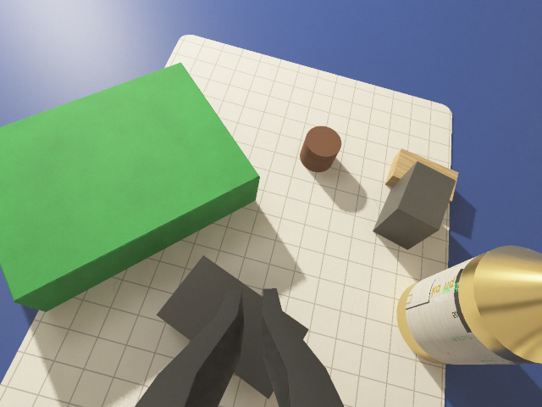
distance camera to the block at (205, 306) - 0.211 m
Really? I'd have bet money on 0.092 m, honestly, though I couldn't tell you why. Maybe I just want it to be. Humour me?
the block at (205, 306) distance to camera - 0.211 m
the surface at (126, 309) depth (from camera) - 0.243 m
